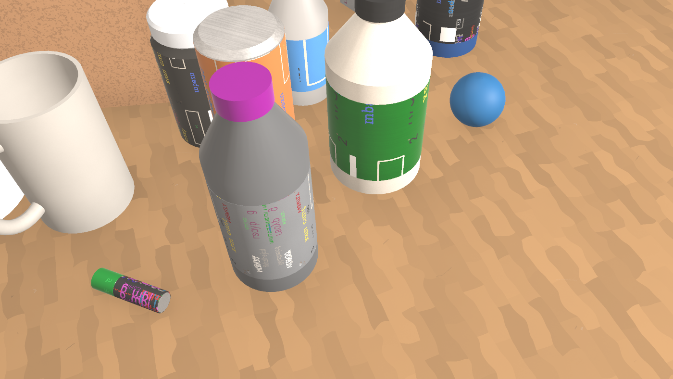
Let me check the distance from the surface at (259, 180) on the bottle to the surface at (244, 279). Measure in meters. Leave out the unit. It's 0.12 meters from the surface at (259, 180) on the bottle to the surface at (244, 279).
0.12
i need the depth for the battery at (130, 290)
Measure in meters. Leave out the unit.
0.416
